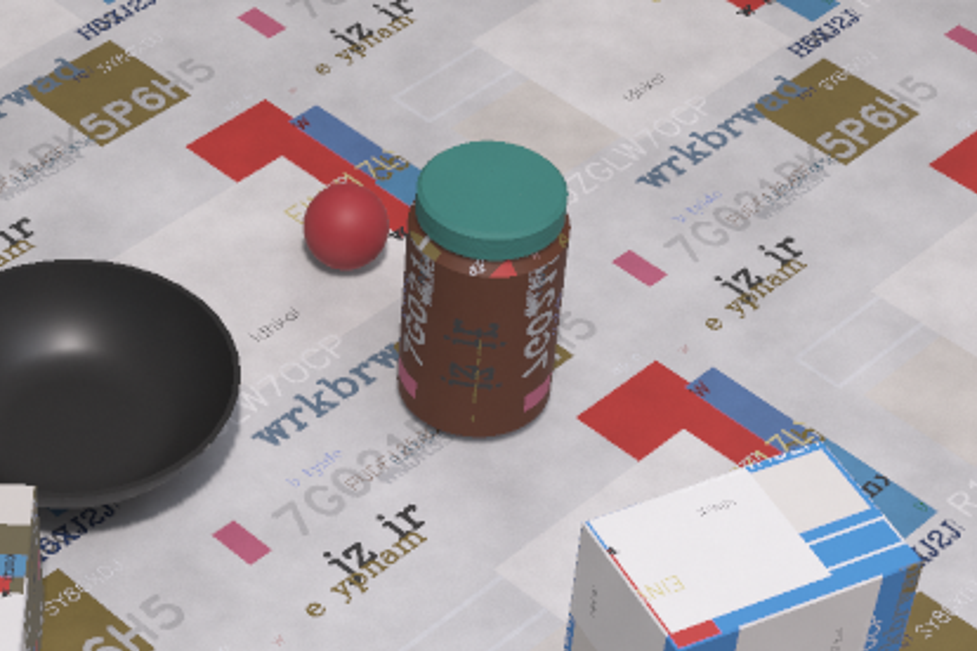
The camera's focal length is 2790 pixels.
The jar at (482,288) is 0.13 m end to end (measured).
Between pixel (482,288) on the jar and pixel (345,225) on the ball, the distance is 0.14 m.
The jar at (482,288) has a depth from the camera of 1.17 m.
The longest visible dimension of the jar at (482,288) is 0.13 m.
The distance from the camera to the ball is 1.28 m.
